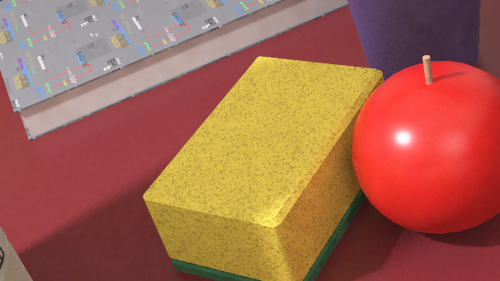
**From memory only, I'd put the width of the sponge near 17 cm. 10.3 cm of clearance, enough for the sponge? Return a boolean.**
True

